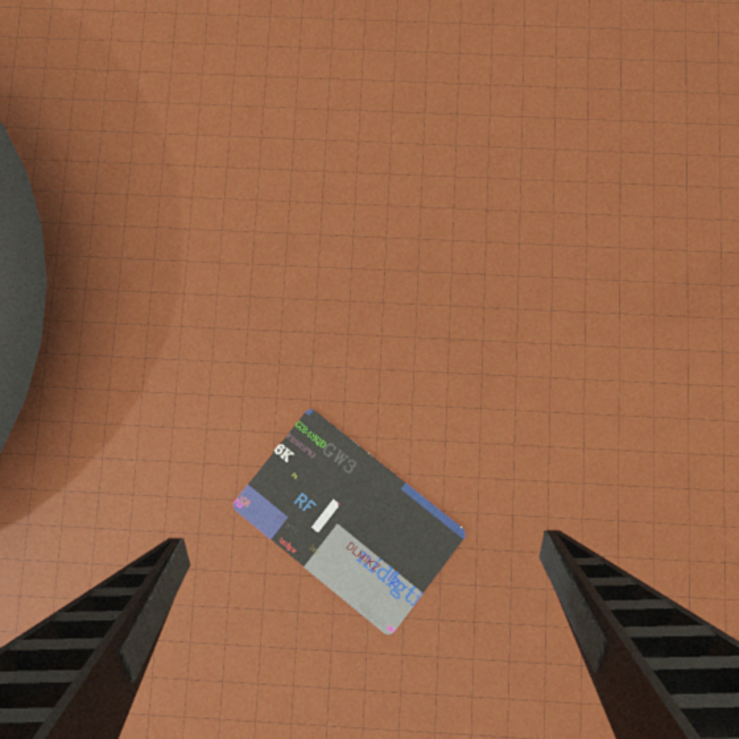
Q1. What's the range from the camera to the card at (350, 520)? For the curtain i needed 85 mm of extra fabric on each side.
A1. 171 mm

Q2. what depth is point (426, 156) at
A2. 183 mm

